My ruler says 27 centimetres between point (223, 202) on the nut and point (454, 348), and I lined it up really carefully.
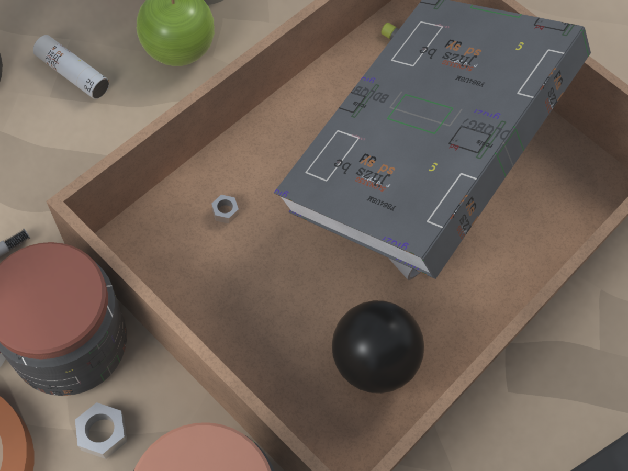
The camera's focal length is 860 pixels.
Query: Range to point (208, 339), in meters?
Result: That's 0.81 metres.
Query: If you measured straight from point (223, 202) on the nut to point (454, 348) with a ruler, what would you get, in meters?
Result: 0.27 metres
